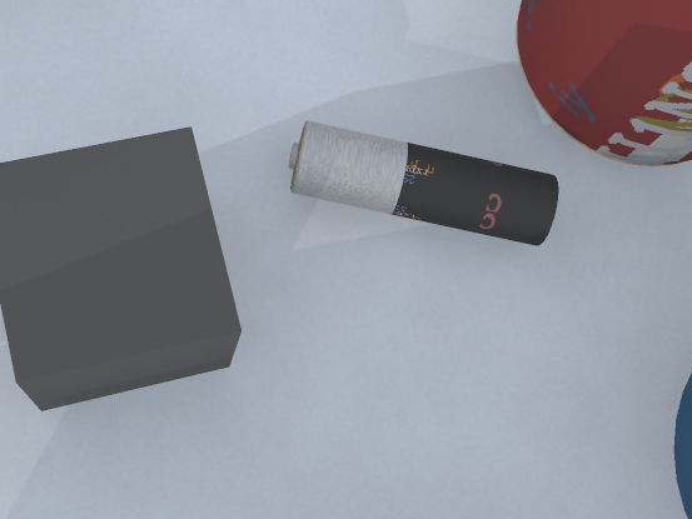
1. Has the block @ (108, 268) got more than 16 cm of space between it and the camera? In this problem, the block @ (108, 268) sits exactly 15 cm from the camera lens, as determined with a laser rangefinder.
no
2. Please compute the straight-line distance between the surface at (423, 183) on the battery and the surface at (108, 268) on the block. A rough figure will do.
~6 cm
